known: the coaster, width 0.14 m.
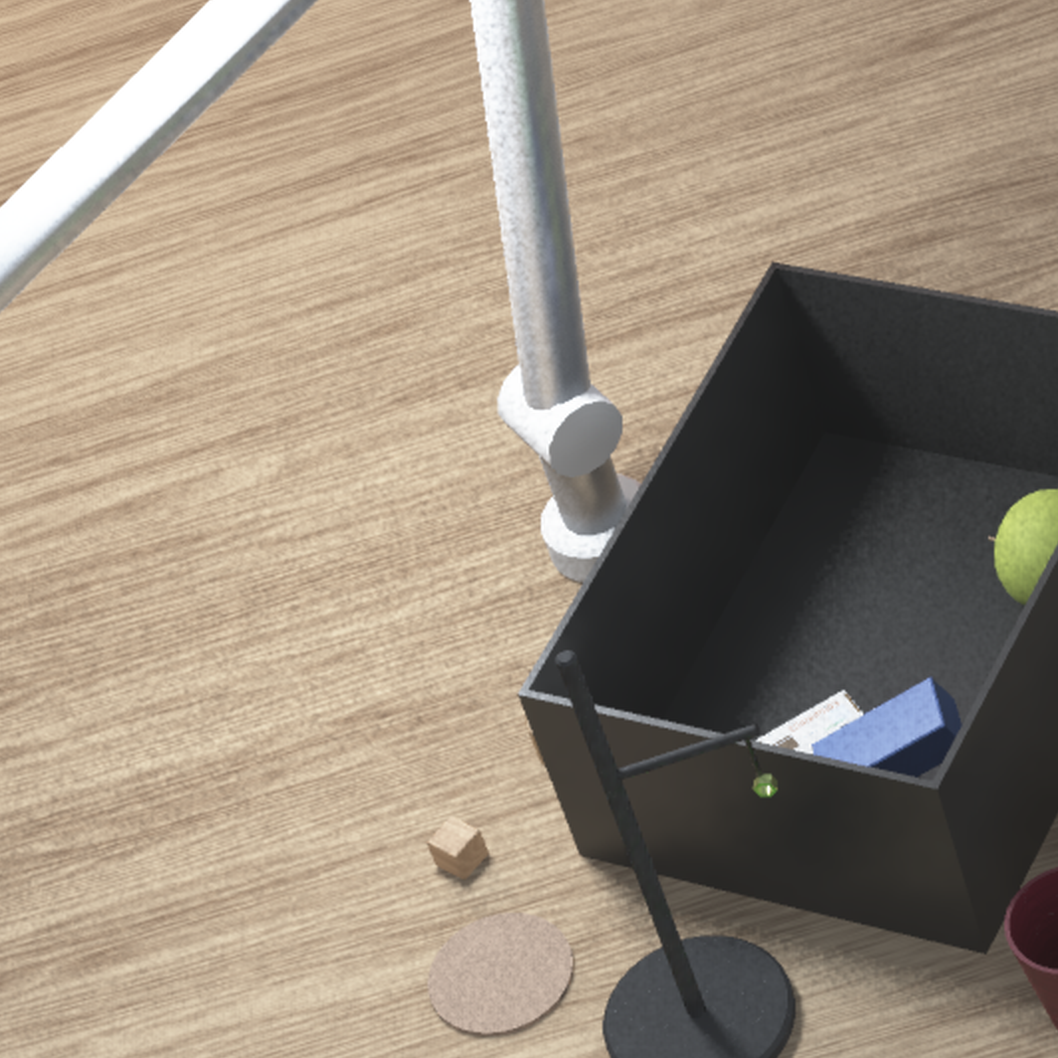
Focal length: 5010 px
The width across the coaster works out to 0.14 m.
